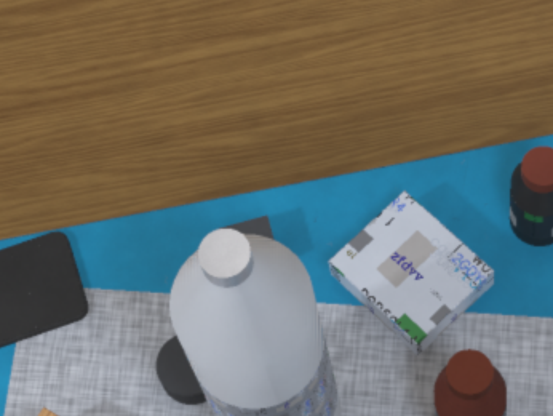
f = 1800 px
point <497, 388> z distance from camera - 46.1 inches.
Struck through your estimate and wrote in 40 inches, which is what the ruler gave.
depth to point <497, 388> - 40 inches.
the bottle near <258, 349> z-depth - 36.2 inches.
